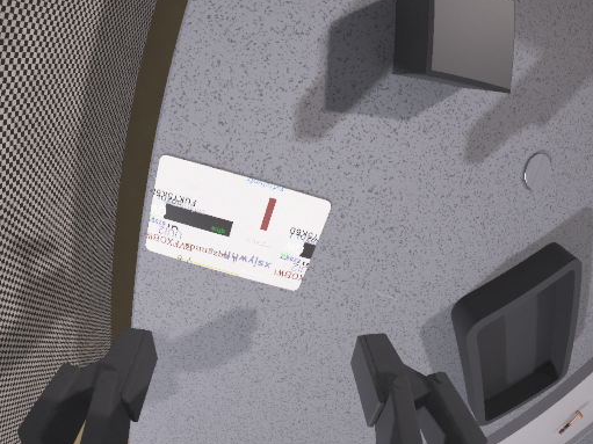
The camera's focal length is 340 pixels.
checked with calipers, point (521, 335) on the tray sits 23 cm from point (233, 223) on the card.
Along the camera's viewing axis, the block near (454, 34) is 9.8 cm out.
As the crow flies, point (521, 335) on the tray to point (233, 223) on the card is 23 cm.
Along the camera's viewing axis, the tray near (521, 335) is 21.2 cm out.
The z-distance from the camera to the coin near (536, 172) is 16.1 cm.
